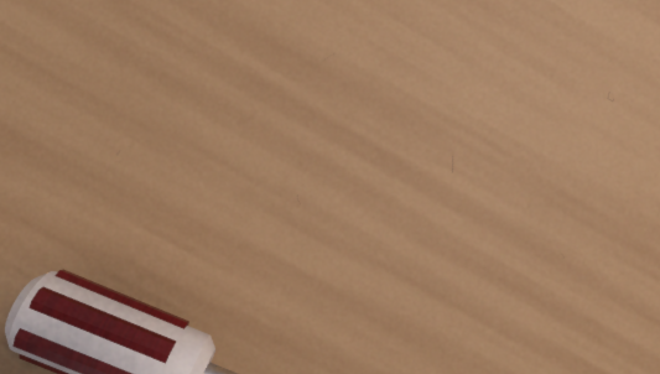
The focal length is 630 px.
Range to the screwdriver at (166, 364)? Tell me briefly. I'd estimate 16.6 cm.
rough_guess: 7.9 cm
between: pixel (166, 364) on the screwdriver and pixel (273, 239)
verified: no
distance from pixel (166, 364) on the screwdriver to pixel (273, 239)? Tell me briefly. approx 4.7 cm
